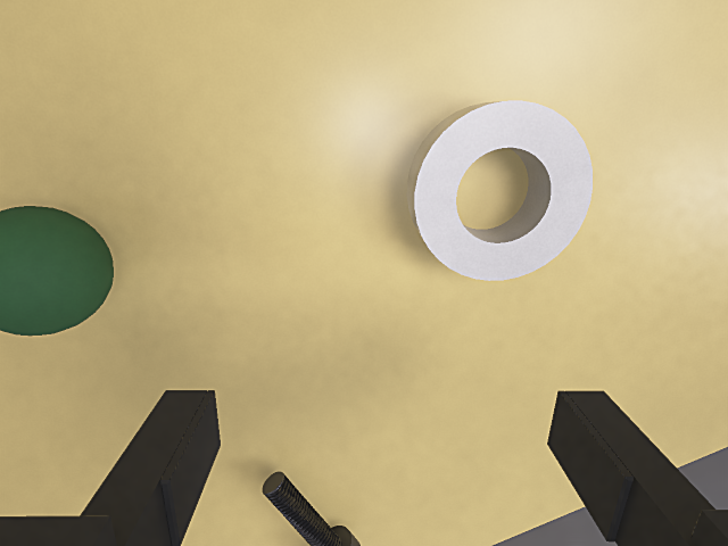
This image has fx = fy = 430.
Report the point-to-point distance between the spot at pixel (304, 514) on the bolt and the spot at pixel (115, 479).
Around 142 mm
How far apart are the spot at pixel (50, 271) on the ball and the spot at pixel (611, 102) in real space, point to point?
Around 192 mm
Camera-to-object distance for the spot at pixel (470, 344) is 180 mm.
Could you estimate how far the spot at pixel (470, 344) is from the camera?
180 mm
